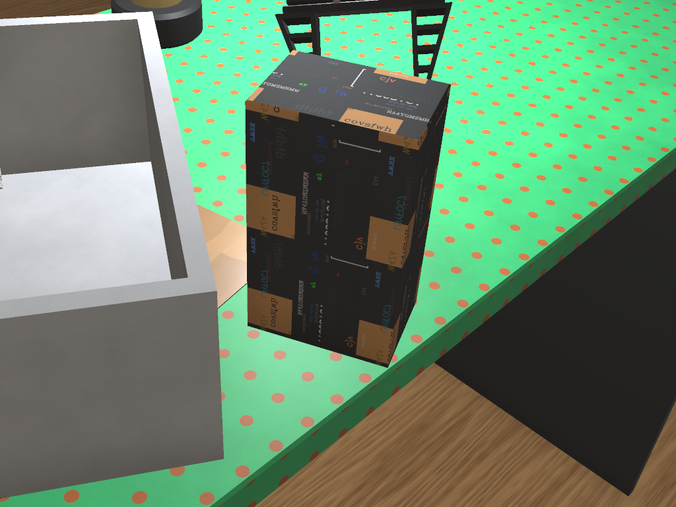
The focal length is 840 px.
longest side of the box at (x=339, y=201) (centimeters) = 17
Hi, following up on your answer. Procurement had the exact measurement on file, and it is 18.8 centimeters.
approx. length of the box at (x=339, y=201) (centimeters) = 18.8
